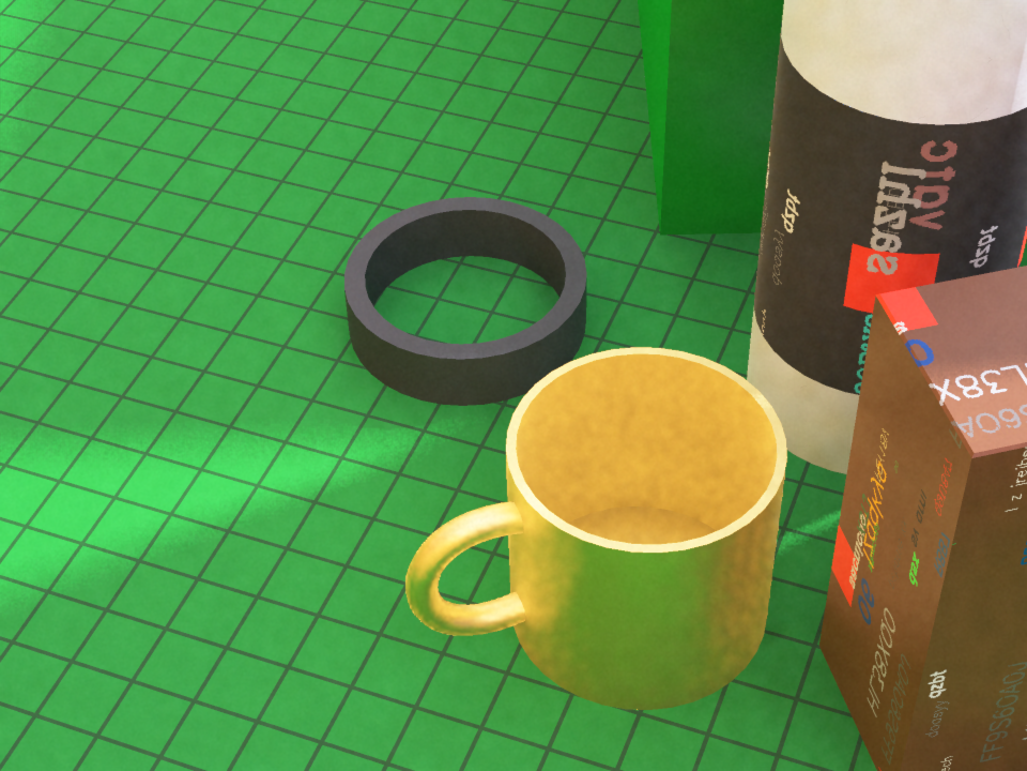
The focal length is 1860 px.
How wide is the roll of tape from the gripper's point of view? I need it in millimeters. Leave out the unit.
89
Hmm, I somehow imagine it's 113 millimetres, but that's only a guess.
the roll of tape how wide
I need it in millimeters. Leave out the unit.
89
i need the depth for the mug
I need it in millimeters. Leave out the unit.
638
